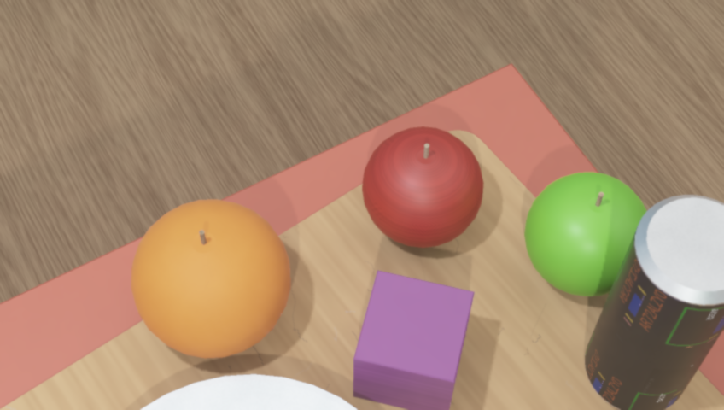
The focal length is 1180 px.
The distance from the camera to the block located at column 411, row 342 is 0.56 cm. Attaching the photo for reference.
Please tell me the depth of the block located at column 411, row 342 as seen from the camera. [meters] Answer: 0.56 cm can't be right. It looks like about 0.565 metres.
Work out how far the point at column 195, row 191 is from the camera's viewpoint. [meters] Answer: 1.461 metres.
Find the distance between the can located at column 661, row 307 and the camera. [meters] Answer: 0.501 metres.
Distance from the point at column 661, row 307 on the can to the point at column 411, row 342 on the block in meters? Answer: 0.124 metres.
